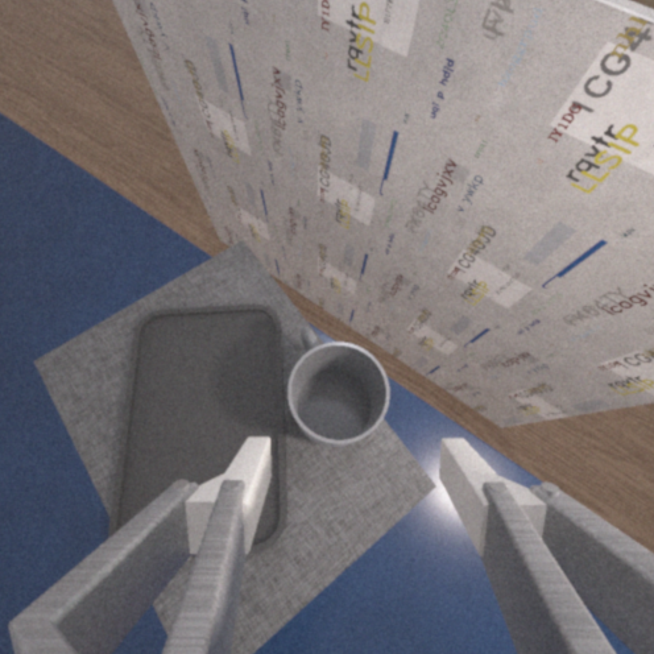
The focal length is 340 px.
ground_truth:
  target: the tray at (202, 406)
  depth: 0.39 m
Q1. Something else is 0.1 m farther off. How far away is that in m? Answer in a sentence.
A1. Going by the figure you gave, it's 0.49 m.

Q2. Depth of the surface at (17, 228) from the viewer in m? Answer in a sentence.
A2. The depth is 0.48 m.

